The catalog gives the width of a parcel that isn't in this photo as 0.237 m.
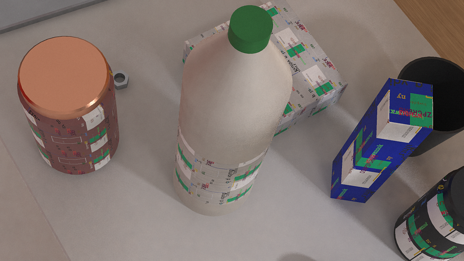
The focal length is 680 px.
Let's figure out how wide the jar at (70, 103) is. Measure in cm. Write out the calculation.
Depth ≈ 63.5 cm
Endpoints: (27, 121), (114, 88)
Size in pixels = √((114 − 27)² + (121 − 88)²) = 93 px
Actual size = depth × size in pixels / focal length = 63.5 × 93 / 680 = 8.7 cm
